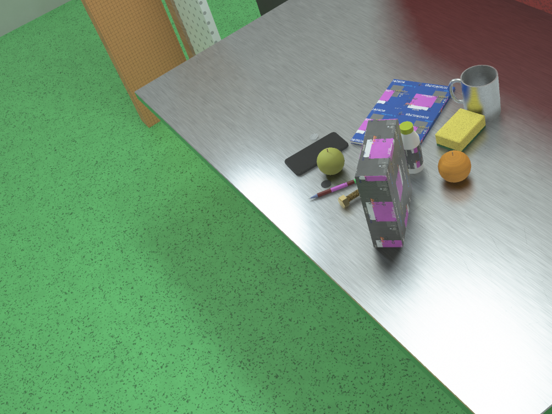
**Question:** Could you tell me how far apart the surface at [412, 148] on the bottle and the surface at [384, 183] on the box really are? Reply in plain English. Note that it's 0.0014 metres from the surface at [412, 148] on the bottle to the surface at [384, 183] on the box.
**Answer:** That 0.0014 metres doesn't fit this picture. I'd estimate 0.25 metres.

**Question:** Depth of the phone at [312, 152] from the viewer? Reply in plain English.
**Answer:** 1.86 metres or so.

